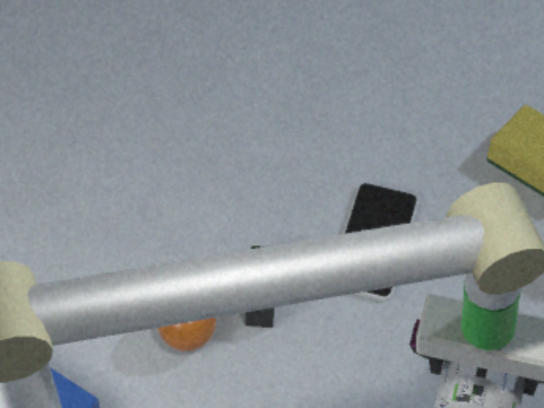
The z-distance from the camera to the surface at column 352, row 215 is 156.8 cm.
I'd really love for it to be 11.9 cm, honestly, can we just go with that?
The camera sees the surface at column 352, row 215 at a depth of 156.8 cm.
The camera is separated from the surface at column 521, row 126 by 160.5 cm.
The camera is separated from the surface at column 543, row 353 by 112.3 cm.
